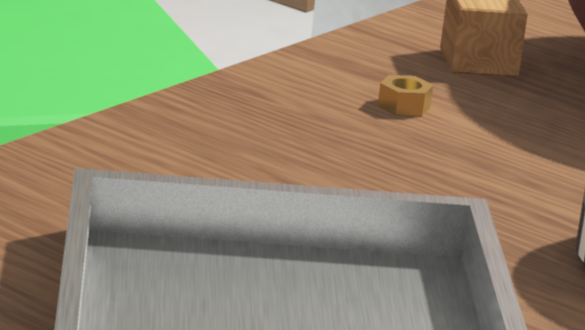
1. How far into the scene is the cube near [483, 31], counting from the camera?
92.3 cm
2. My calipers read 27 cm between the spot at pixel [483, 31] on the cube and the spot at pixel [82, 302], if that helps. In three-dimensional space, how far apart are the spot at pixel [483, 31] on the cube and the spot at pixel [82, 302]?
27 cm
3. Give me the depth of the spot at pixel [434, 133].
79.1 cm
